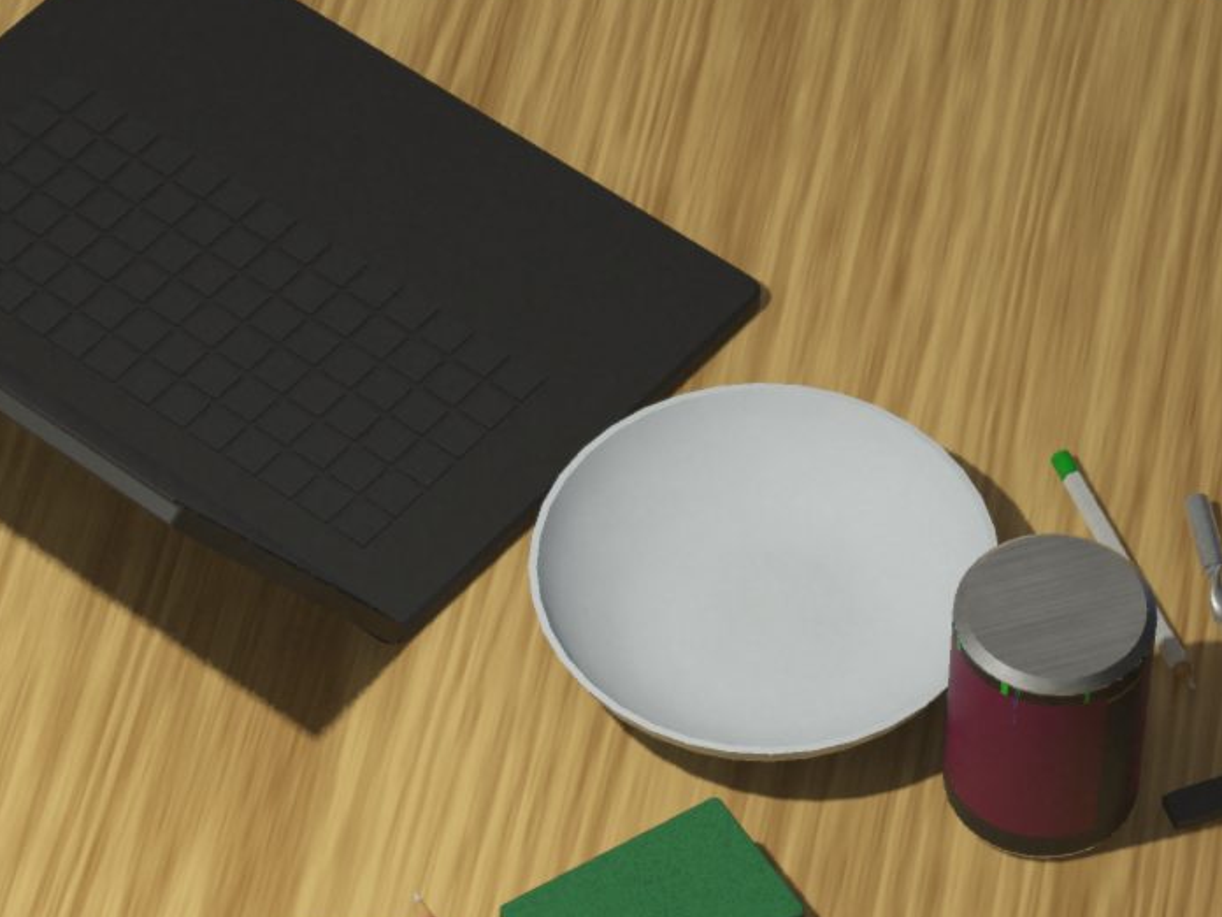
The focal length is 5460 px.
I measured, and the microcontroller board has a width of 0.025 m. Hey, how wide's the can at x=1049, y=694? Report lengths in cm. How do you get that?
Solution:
Depth ~ 198.8 cm
Edge pixels: (948, 684), (1147, 706)
Apparent span = sqrt((1147 - 948)**2 + (706 - 684)**2) = 200 px
True span = depth * apparent span / focal length = 198.8 * 200 / 5460 = 7.3 cm
